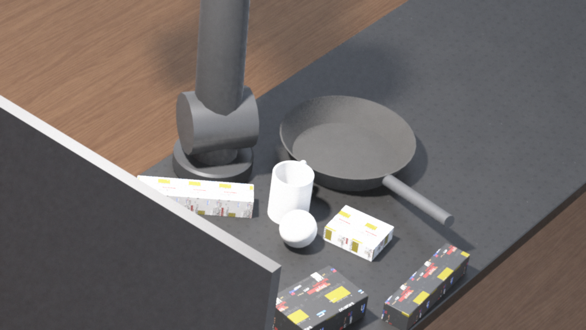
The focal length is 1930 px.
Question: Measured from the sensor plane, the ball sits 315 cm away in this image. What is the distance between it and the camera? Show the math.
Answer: Distance = 315.0 cm (your figure)
Answer: 315.0 cm
